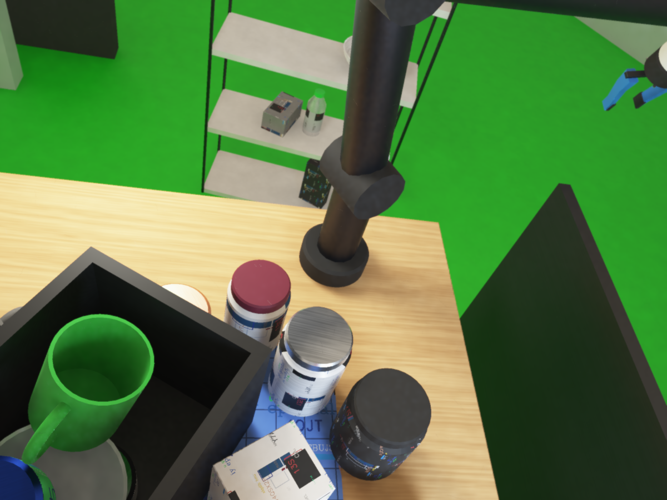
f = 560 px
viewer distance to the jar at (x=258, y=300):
60.1 cm
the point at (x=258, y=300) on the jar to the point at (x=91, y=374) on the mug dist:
17.6 cm
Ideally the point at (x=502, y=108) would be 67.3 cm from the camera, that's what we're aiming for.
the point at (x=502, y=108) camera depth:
262.5 cm
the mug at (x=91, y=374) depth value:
53 cm
